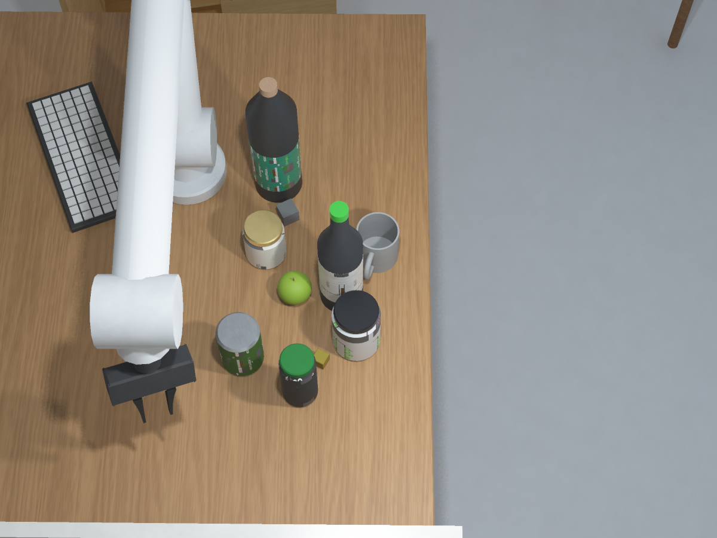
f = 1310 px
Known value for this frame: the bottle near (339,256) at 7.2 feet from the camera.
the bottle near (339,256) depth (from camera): 7.2 feet
